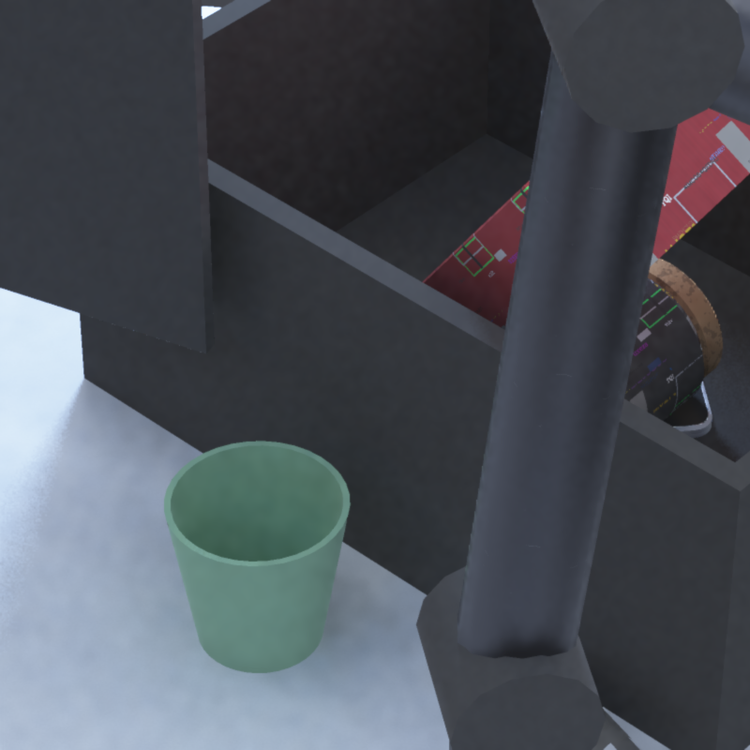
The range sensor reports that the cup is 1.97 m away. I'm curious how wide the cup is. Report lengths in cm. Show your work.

Distance from the camera ≈ 197.0 cm (your figure)
Edge pixels: (172, 538), (334, 572)
Size in pixels = sqrt((334 - 172)^2 + (572 - 538)^2) = 166 px
Focal length ≈ 3430 px
Real size = distance from the camera * size in pixels / focal length = 197.0 * 166 / 3430 = 9.5 cm
